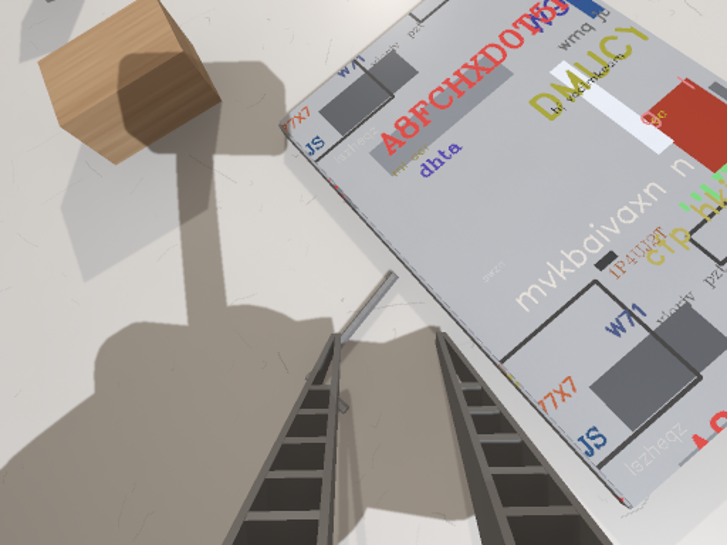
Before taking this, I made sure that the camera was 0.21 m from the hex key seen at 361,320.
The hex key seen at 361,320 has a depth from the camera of 0.21 m.
